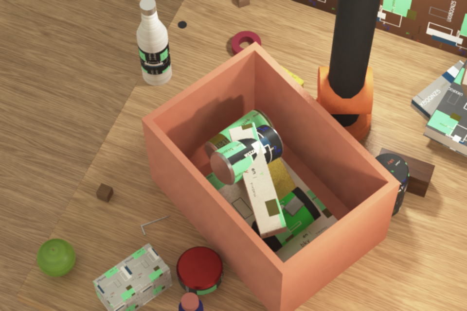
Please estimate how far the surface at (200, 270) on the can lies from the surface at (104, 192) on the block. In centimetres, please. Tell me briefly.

roughly 25 centimetres

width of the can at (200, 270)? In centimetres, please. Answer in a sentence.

That'd be about 8 centimetres.

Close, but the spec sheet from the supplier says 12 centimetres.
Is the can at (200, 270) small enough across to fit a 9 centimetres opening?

no

